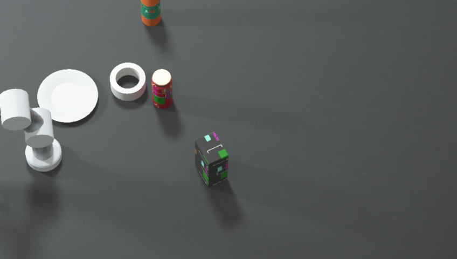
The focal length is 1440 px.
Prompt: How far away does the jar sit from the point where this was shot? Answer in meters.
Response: roughly 4.35 meters

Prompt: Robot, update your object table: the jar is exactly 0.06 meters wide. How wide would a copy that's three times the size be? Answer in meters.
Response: 0.18 meters

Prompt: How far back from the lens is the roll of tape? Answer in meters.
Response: roughly 4.48 meters

